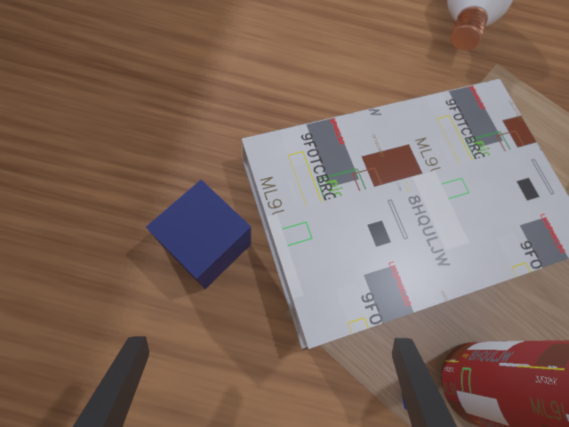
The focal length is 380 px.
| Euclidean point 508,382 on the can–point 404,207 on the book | 0.121 metres |
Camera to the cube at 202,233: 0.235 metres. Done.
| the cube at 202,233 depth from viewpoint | 0.235 metres |
